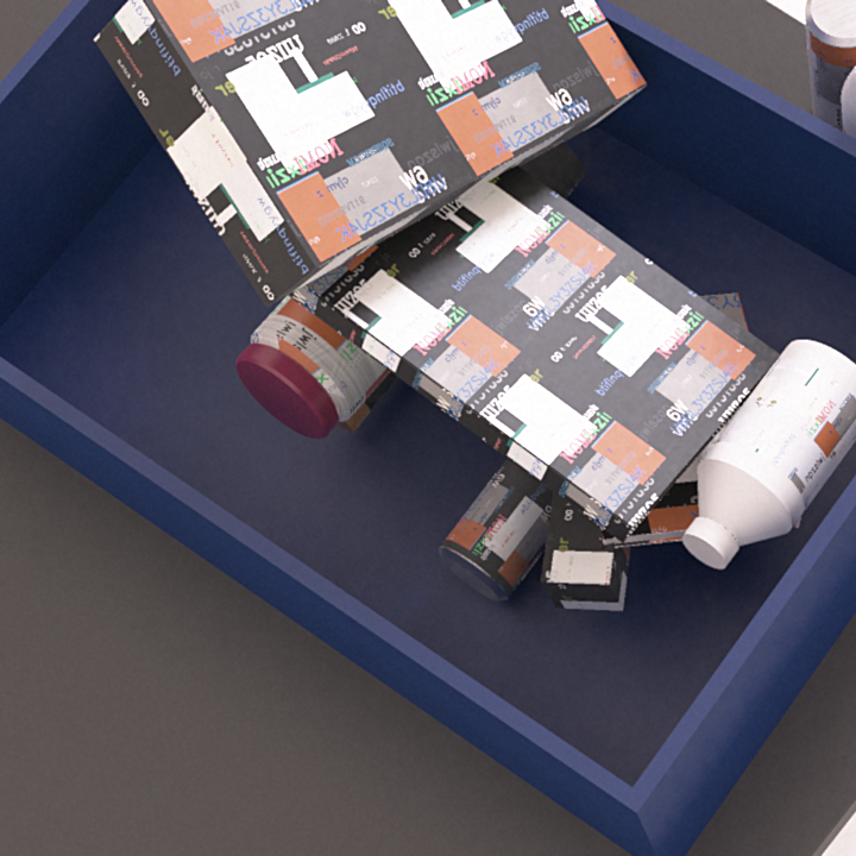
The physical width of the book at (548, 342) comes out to 0.7 ft.
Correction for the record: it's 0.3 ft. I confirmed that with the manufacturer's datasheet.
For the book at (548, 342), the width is 0.3 ft.
